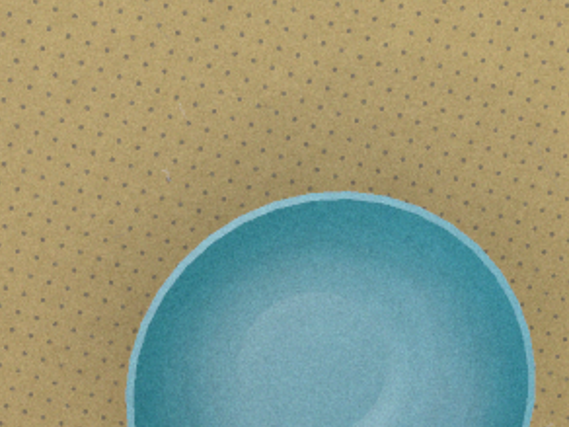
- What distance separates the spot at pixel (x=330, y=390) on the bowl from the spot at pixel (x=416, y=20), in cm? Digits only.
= 17
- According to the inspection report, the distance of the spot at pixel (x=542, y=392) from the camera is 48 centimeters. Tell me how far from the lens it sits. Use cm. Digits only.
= 48
